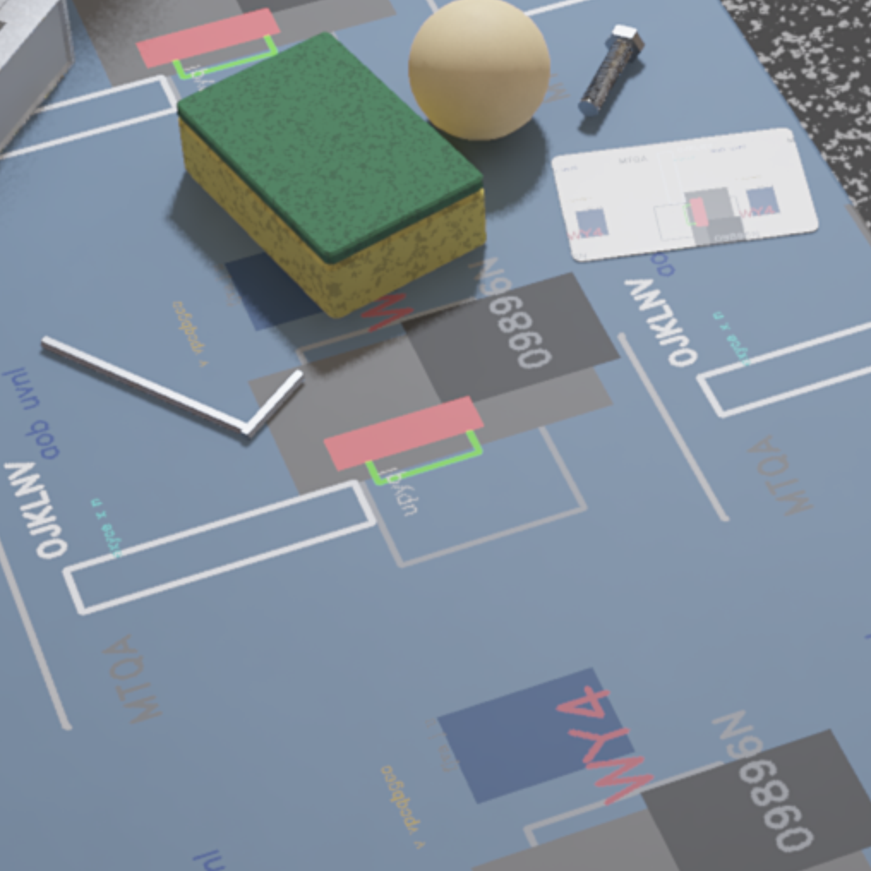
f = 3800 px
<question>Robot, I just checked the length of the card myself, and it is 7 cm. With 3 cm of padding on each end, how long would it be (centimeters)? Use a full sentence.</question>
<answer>It works out to 13 cm.</answer>
